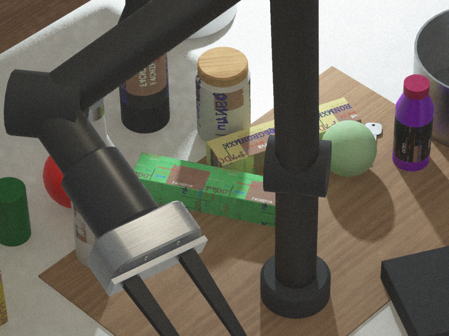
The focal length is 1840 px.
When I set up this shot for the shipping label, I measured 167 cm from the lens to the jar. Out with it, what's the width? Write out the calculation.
Depth = 167.0 cm (from the question)
Edge pixels: (196, 94), (250, 93)
Size in the image = sqrt((250 - 196)**2 + (94 - 93)**2) = 54 px
Actual size = depth * size in the image / focal length = 167.0 * 54 / 1840 = 4.9 cm
